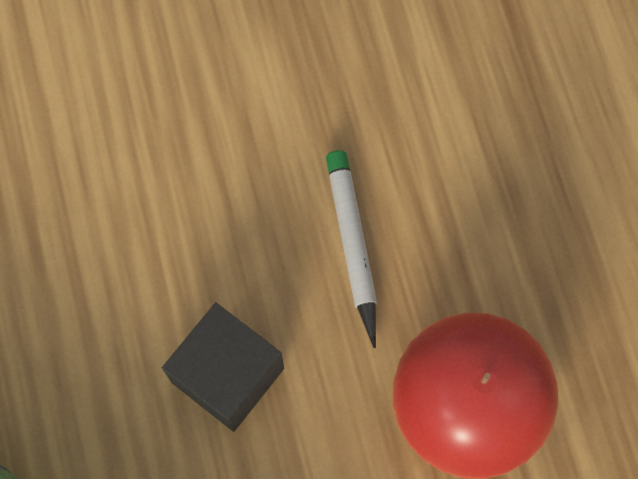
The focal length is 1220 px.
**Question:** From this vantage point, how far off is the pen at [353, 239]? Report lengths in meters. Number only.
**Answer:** 0.558

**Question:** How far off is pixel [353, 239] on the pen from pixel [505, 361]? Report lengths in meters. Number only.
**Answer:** 0.104

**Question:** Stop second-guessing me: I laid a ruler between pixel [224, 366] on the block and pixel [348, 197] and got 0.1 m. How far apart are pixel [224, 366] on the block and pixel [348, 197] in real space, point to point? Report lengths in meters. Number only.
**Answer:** 0.1

